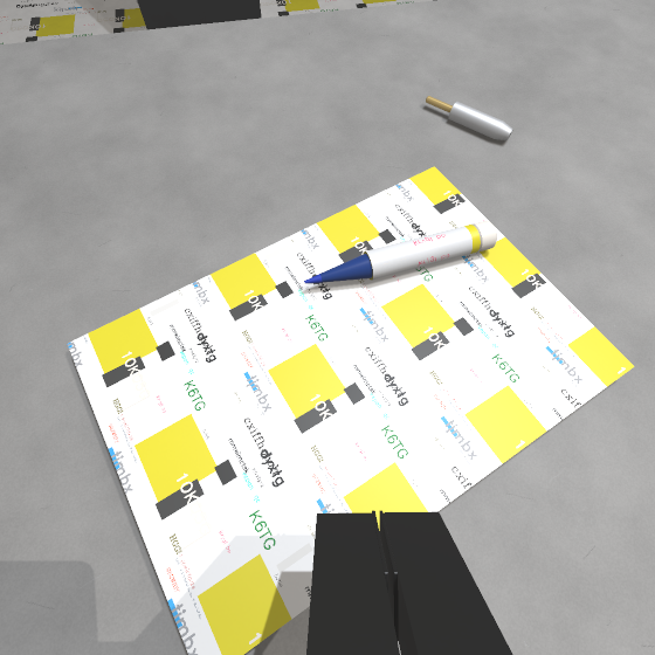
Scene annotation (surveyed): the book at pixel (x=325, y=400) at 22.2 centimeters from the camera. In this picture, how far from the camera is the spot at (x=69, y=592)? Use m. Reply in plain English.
The distance from the camera to the spot at (x=69, y=592) is 0.195 metres.
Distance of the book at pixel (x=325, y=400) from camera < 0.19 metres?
No.
